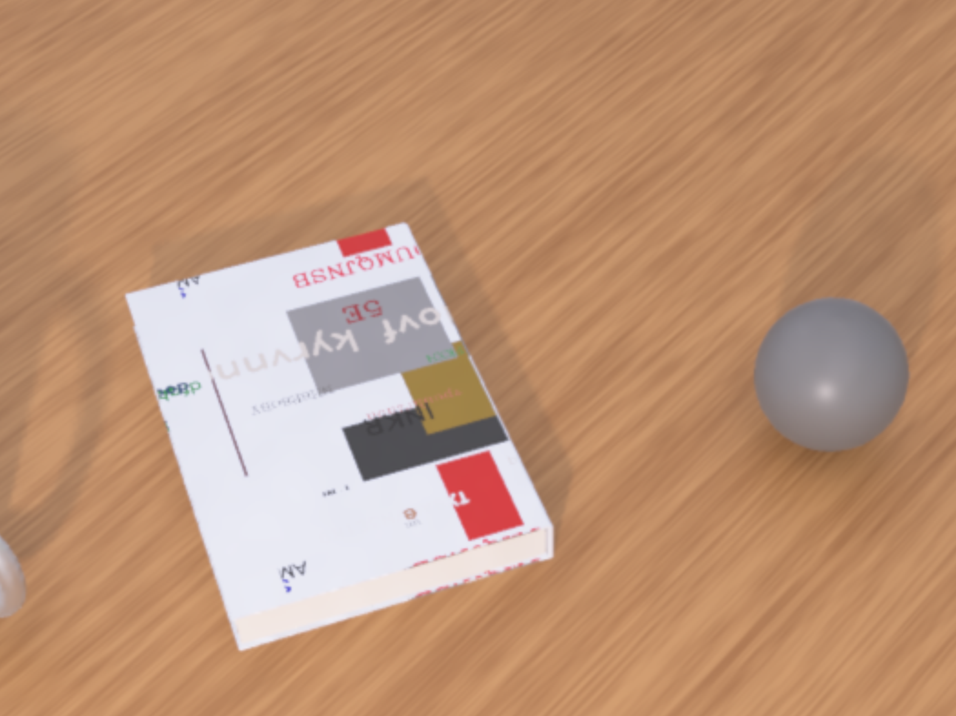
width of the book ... 5 in
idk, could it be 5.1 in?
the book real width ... 5 in
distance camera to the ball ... 28.2 in
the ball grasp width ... 2.4 in
